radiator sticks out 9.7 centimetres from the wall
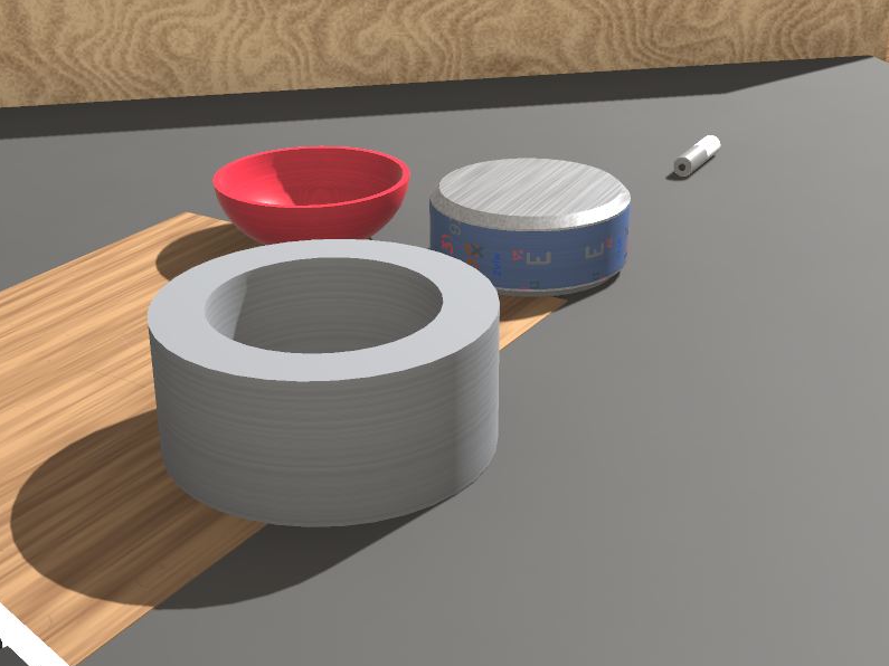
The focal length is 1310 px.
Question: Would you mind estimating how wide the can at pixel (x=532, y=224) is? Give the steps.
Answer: Distance from the camera ~ 54.4 cm
Edge pixels: (429, 227), (629, 227)
Size in the image = 629 - 429 = 200 px
Physical size = distance from the camera * size in the image / focal length = 54.4 * 200 / 1310 = 8.3 cm
